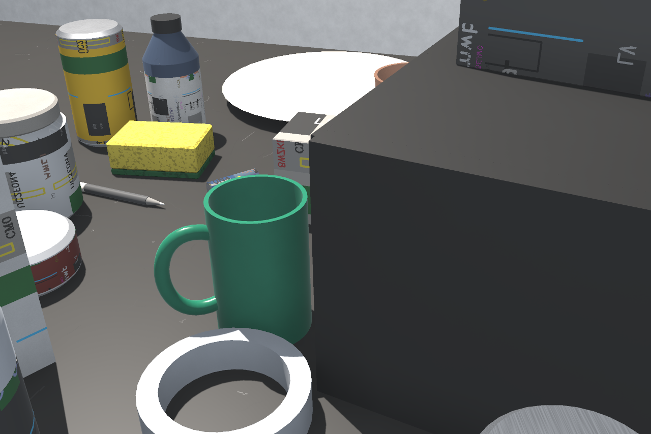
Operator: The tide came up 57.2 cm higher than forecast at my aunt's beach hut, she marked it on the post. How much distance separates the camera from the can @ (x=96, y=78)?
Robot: 72.5 cm
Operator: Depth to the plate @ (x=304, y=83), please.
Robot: 91.7 cm
